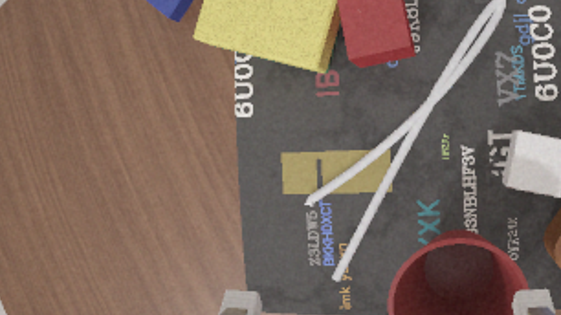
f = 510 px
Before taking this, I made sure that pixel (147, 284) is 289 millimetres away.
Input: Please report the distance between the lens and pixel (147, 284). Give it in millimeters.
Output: 289 millimetres
